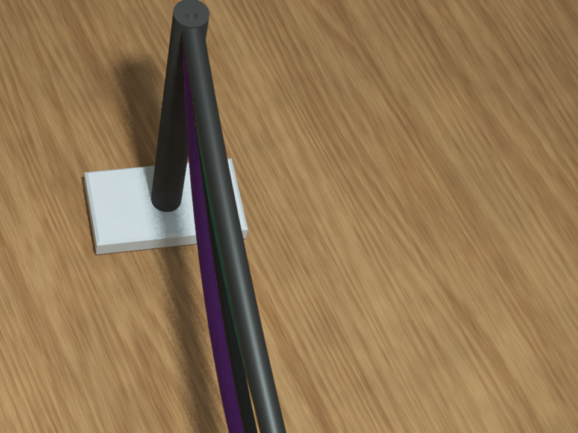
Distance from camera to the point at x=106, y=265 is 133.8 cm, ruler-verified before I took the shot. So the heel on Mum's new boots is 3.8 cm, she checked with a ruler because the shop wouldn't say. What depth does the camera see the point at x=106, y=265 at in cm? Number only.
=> 133.8
